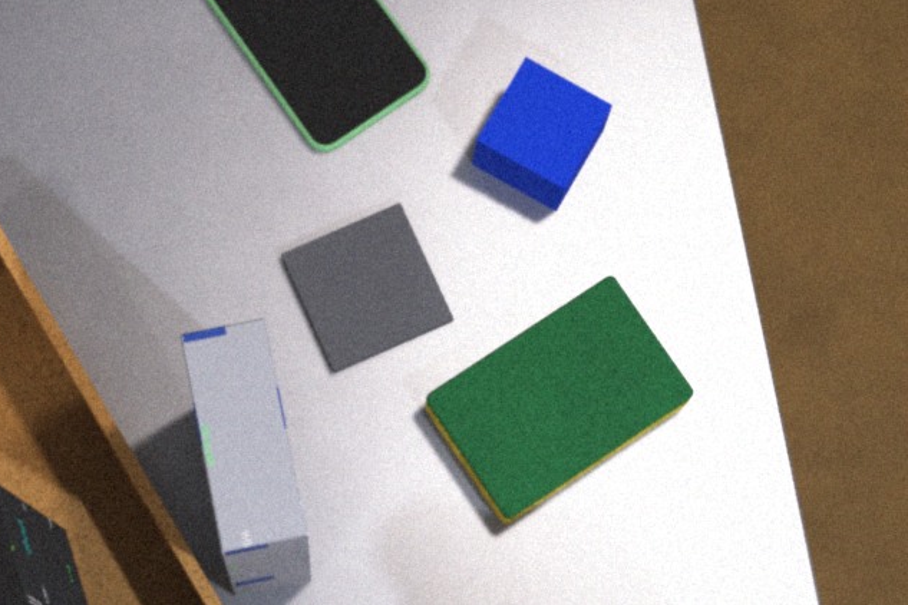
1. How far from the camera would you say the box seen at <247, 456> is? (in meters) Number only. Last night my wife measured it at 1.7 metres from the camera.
1.7
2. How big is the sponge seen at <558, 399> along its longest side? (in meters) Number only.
0.15
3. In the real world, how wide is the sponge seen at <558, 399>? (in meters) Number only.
0.1
